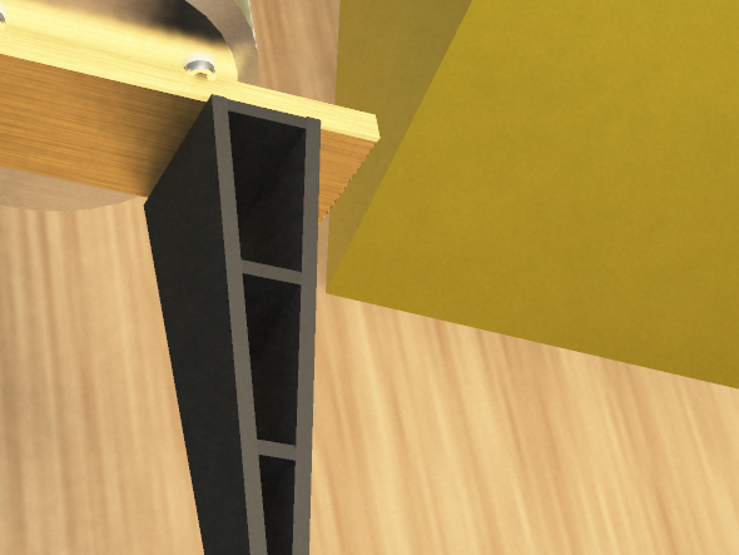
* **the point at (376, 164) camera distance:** 49 centimetres
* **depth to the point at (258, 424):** 32 centimetres
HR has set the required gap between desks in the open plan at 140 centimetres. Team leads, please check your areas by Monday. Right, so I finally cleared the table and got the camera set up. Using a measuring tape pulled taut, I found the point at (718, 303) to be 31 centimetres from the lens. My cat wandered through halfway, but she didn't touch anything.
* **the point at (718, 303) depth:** 31 centimetres
